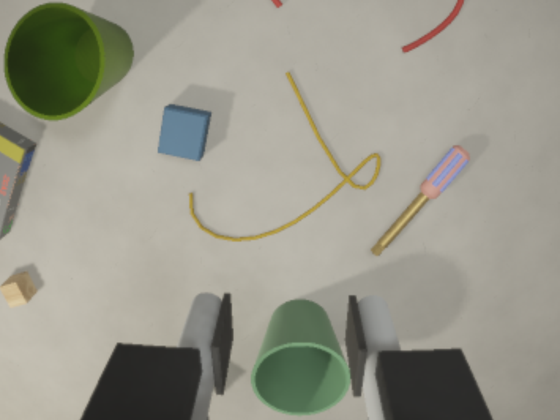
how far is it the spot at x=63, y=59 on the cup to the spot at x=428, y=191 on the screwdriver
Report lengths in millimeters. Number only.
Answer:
288
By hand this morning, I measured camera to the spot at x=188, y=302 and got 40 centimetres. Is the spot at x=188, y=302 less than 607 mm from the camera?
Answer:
yes
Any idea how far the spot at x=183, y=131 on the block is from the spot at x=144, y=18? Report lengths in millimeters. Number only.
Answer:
92
